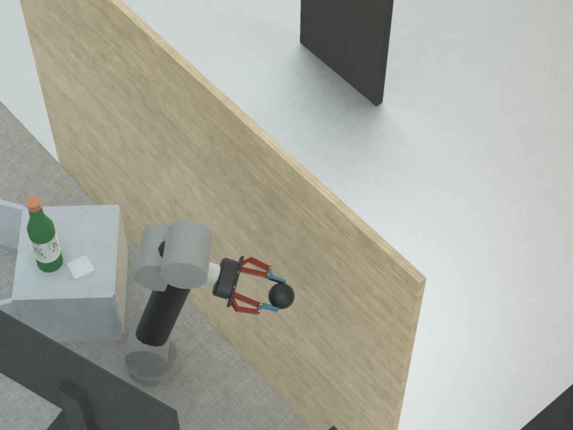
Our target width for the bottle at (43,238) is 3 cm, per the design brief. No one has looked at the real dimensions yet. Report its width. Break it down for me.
Distance from the camera ≈ 254.8 cm
Edge pixels: (29, 238), (54, 230)
Size in pixels = √((54 − 29)² + (238 − 230)²) = 26 px
Focal length ≈ 1140 px
True size = distance from the camera × size in pixels / focal length = 254.8 × 26 / 1140 = 5.8 cm
